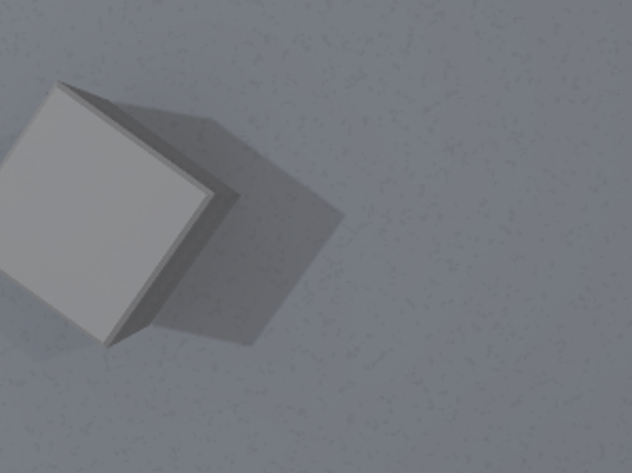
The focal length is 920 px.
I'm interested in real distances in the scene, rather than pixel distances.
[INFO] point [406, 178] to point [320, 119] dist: 2 cm
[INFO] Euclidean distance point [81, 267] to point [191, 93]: 4.5 cm
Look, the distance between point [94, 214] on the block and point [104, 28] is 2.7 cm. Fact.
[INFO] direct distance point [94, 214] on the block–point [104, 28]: 2.7 cm
